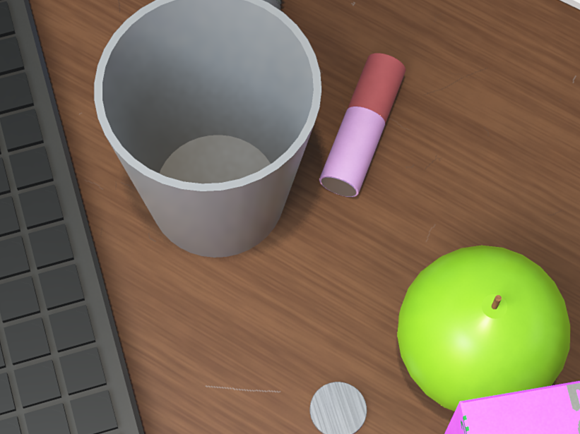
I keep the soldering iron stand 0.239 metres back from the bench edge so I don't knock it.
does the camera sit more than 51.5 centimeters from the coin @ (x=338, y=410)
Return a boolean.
true
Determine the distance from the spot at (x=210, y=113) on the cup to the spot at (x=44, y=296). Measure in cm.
about 10.7 centimeters
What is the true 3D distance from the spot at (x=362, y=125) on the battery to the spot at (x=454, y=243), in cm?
about 6.6 centimeters
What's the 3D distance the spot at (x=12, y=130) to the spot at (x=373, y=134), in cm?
about 15.9 centimeters
